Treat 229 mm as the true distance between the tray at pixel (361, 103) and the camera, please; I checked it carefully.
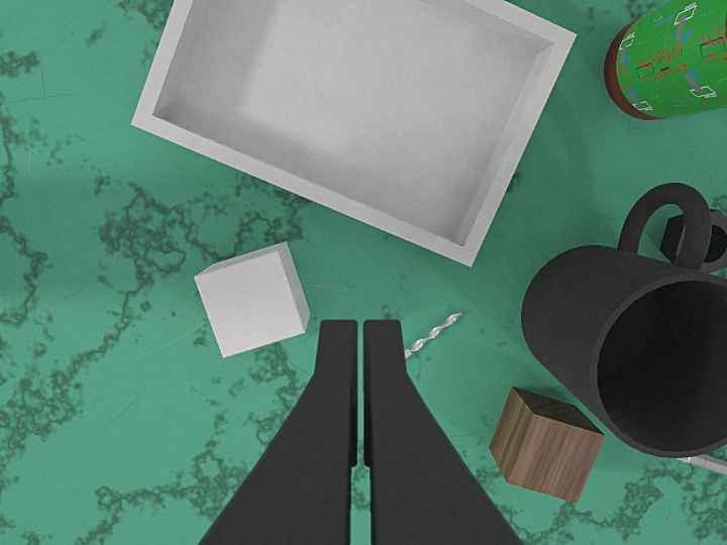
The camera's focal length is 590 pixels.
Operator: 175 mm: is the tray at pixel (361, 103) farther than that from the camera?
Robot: yep
